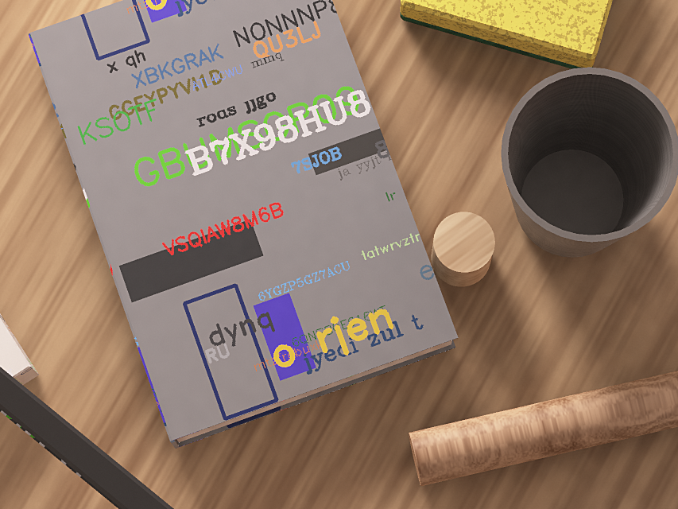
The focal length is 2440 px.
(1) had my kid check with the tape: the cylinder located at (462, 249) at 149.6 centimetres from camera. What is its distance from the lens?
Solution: It's 149.6 centimetres away.
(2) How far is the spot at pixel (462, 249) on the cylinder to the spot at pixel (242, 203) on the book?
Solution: Straight line: 14 centimetres.
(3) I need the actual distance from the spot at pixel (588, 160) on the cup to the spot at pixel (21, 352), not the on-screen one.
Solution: It comes to 37.7 centimetres.
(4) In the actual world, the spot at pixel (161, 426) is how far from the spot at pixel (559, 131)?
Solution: Straight line: 30.9 centimetres.
